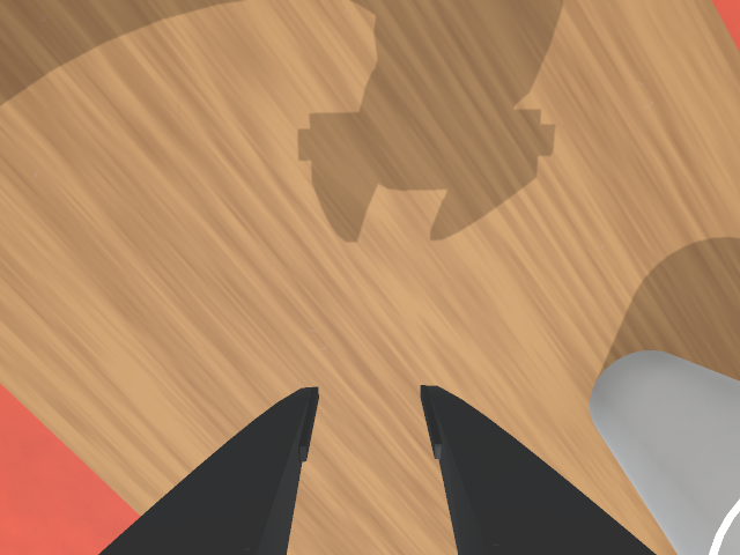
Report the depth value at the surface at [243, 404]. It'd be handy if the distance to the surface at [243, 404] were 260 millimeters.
266 millimeters.

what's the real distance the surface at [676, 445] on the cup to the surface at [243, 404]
216 millimeters.

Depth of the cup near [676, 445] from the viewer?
190 millimeters.

